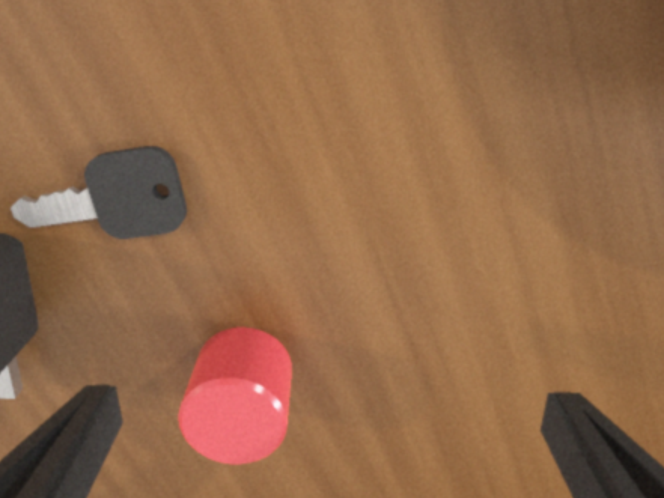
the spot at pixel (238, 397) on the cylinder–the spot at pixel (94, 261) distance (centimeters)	5.1
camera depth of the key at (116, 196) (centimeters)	12.1
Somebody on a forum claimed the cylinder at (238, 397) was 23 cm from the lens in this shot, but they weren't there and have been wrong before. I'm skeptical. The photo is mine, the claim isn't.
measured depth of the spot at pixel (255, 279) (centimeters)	13.5
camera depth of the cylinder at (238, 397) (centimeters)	12.2
